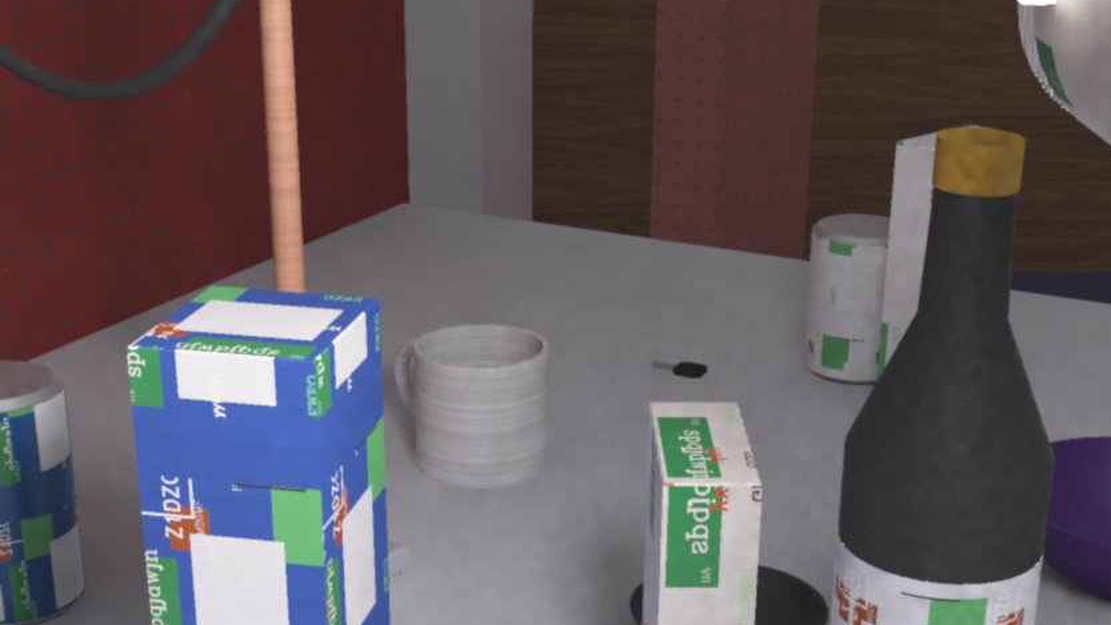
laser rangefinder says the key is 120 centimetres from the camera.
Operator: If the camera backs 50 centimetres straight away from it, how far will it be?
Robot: 170 centimetres
